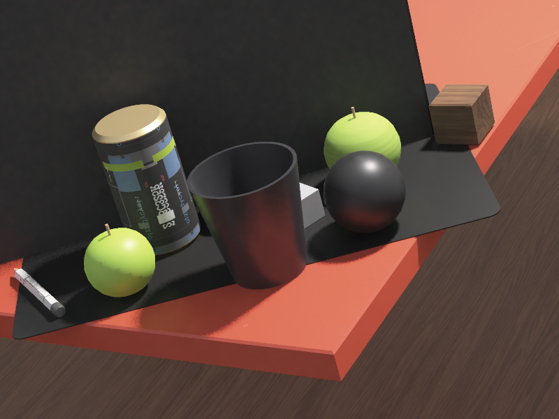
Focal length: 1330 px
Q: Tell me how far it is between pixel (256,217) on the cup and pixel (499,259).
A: My estimate is 160.8 centimeters.
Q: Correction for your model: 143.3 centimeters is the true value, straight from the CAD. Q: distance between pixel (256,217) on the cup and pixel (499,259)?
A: Straight line: 143.3 centimeters.
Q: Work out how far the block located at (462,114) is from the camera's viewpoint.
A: That's 107.4 centimeters.
